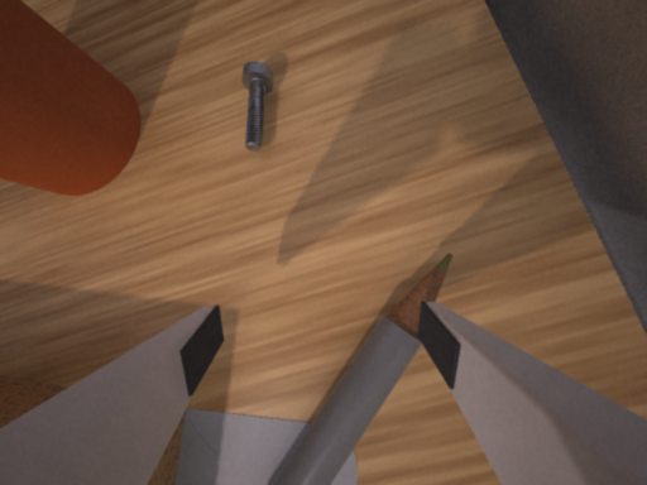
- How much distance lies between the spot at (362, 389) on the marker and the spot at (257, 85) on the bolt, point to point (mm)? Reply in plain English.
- Straight line: 142 millimeters.
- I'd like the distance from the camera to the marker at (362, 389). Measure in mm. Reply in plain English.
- Maybe 90 millimeters.
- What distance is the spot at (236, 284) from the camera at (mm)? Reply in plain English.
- Maybe 119 millimeters.
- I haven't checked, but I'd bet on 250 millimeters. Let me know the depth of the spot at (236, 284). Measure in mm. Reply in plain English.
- The spot at (236, 284) sits about 119 millimeters away.
